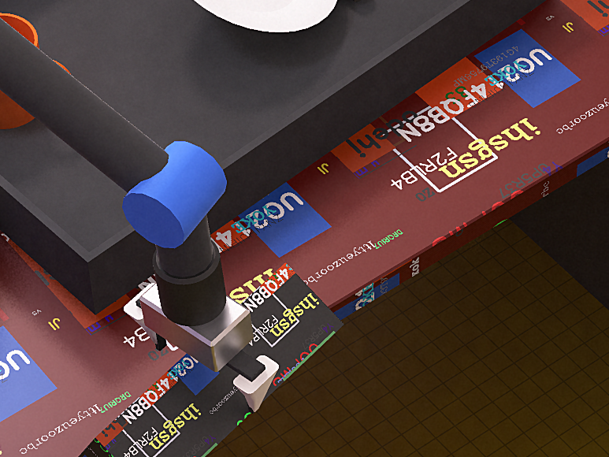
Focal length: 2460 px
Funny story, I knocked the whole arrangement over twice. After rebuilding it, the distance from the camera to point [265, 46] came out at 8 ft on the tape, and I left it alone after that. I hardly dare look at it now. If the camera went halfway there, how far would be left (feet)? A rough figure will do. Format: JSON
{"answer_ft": 4}
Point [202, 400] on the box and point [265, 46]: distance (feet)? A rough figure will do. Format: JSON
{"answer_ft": 2}
